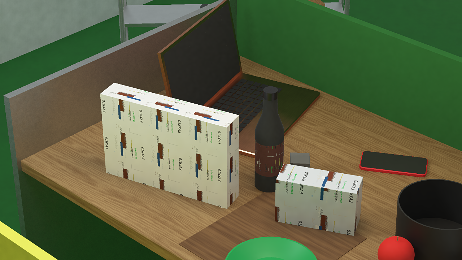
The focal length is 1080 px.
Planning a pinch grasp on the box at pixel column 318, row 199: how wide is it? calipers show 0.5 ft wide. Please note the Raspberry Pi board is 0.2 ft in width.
0.5 ft

